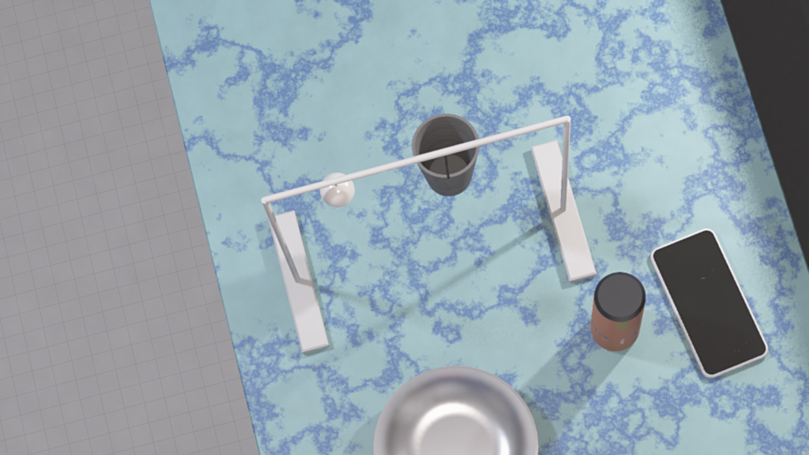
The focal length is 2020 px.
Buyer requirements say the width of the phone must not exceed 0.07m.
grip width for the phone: 0.08m
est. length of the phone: 0.15m
